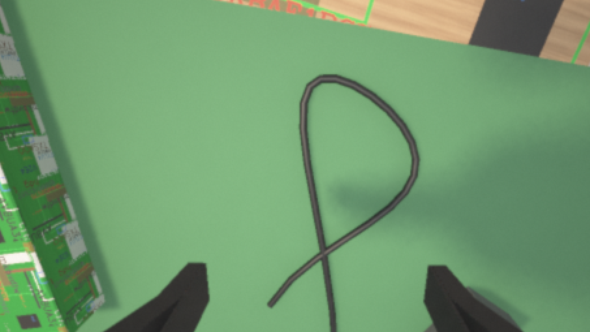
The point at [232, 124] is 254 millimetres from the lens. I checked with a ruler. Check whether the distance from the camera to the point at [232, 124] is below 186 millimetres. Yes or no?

no

